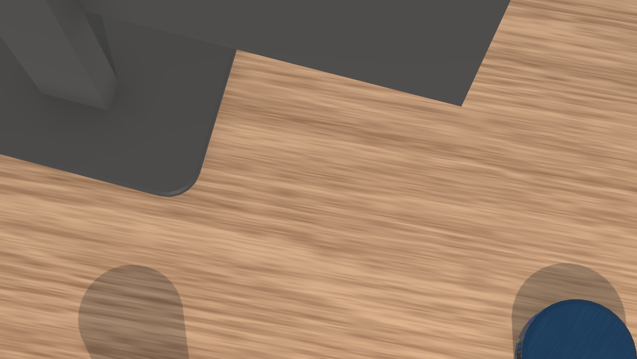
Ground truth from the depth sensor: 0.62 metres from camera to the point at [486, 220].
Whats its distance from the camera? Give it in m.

0.62 metres

